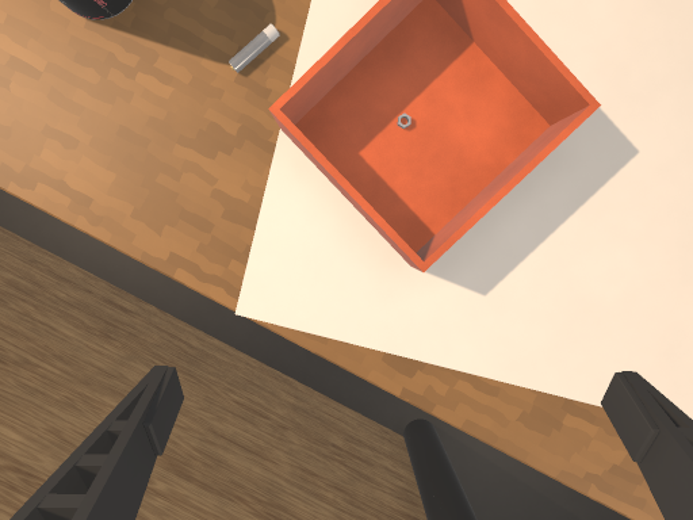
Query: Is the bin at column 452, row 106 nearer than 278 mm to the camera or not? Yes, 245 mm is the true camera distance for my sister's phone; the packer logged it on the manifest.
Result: No.
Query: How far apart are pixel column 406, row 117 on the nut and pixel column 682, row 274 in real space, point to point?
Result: Straight line: 258 mm.
